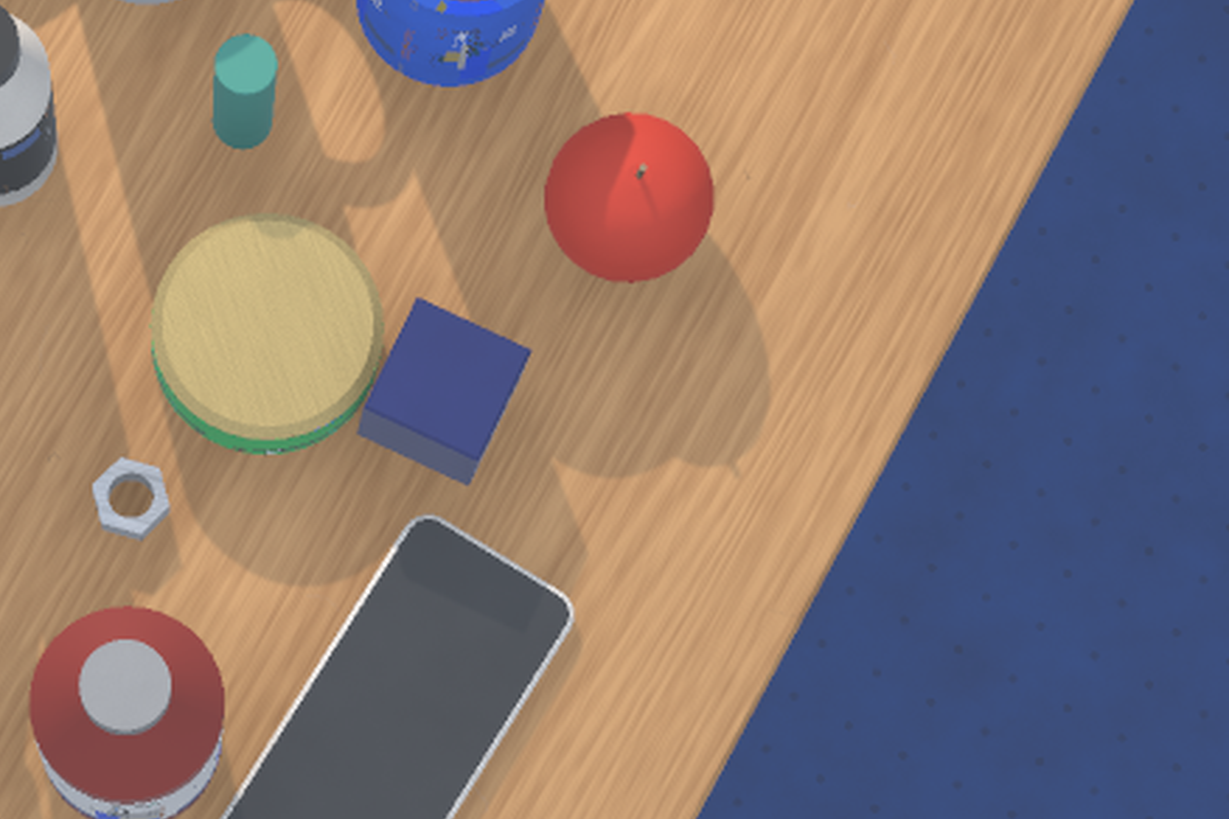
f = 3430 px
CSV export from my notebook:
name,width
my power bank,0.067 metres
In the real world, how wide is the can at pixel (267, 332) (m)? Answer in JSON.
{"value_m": 0.08}

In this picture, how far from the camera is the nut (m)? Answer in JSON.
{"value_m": 1.26}

